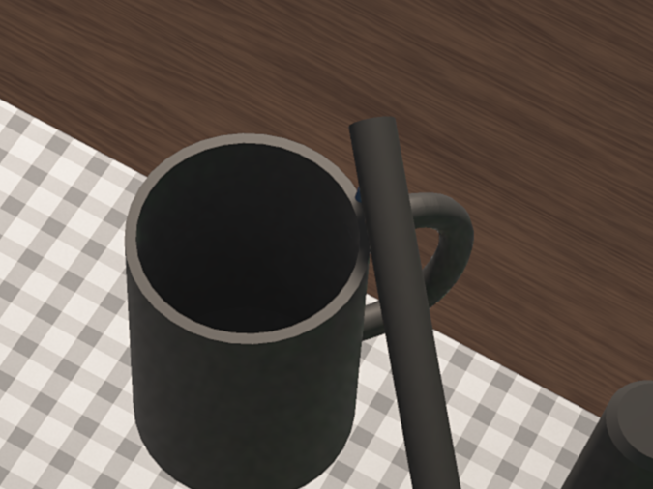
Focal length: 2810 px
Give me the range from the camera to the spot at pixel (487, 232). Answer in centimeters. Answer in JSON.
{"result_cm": 212.8}
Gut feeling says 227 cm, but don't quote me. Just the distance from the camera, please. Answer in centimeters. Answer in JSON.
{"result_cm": 212.8}
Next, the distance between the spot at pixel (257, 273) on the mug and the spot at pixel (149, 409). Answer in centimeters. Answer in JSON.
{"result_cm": 5.8}
